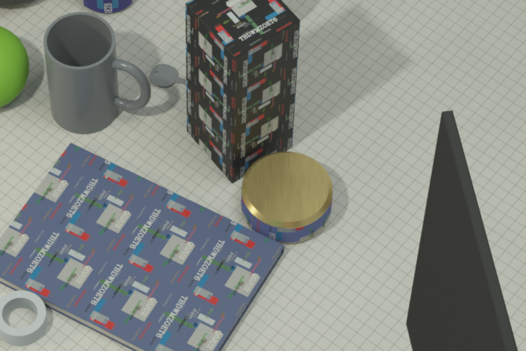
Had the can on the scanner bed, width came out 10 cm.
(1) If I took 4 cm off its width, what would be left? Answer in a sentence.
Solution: That comes to 6 cm.
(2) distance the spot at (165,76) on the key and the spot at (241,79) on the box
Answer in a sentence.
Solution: The spot at (165,76) on the key and the spot at (241,79) on the box are 25 cm apart.
